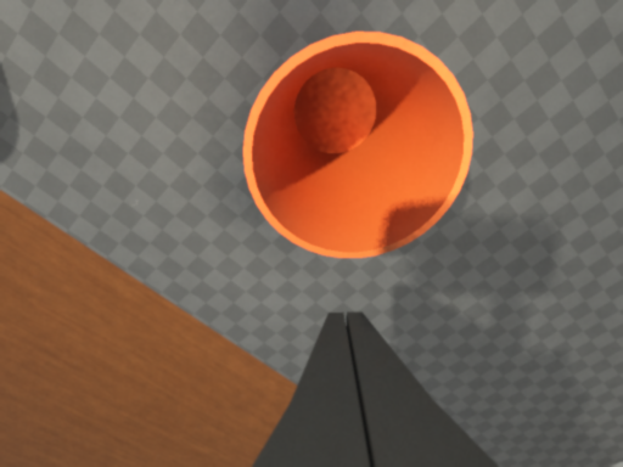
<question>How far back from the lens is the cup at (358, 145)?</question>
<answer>Close to 23.5 centimeters.</answer>
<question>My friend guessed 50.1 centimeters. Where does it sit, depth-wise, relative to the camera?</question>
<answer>Its depth is about 23.5 centimeters.</answer>
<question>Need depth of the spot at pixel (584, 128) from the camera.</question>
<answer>23.7 centimeters from the camera.</answer>
